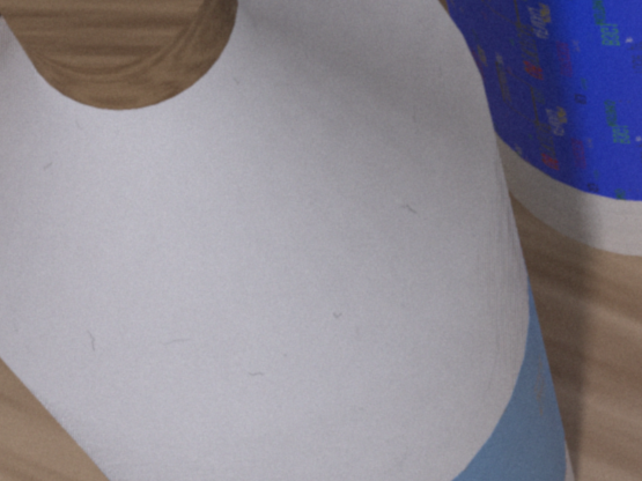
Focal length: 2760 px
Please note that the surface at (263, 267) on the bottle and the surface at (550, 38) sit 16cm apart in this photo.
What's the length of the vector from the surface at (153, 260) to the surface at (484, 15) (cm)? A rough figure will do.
18

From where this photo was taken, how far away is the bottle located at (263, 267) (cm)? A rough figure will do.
38

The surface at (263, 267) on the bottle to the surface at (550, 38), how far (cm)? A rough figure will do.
16

